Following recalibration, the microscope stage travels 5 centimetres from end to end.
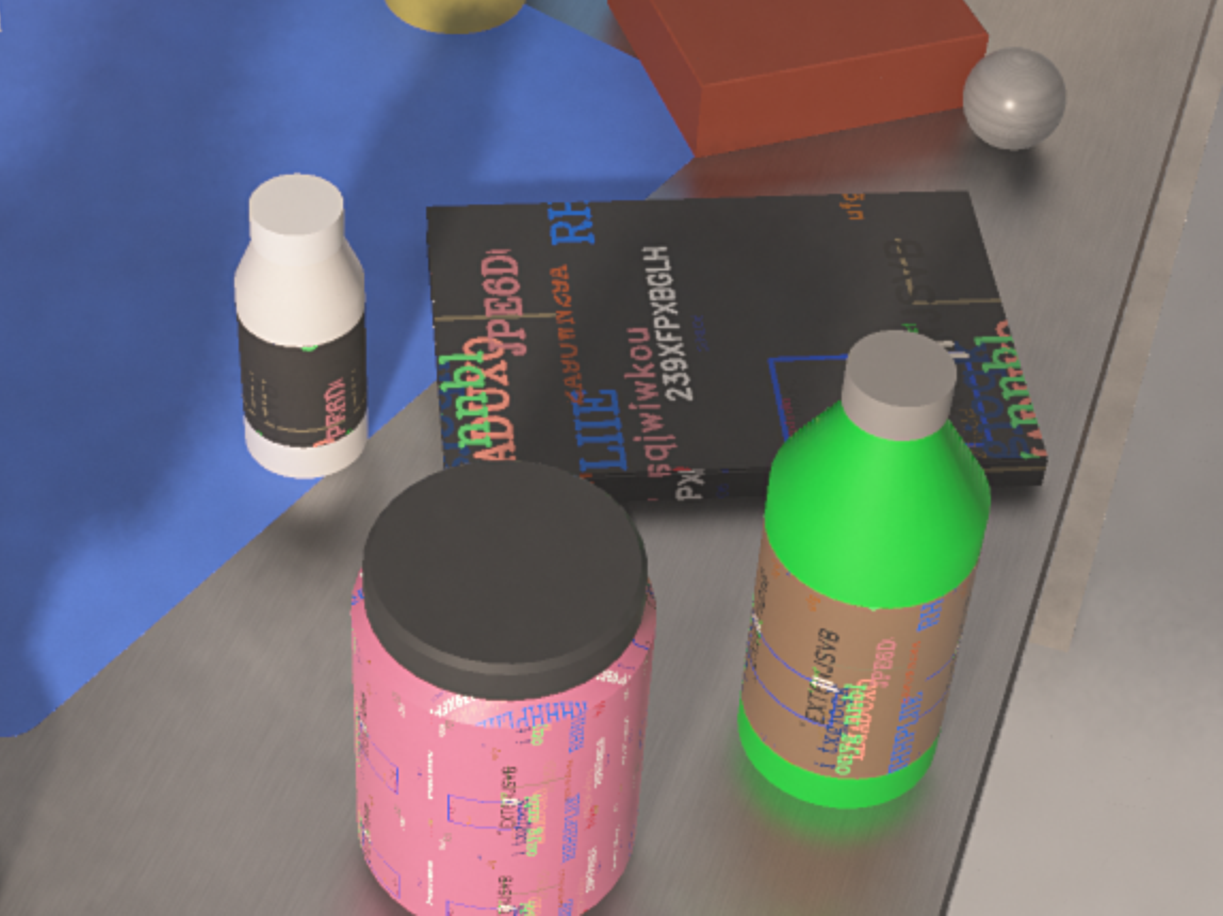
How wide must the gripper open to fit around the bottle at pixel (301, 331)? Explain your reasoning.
Depth ~ 86.0 cm
Opposite edges: (239, 330), (365, 322)
Span in the image = sqrt((365 - 239)**2 + (330 - 322)**2) = 126 px
Focal length ~ 2630 px
Real span = depth * span in the image / focal length = 86.0 * 126 / 2630 = 4.1 cm
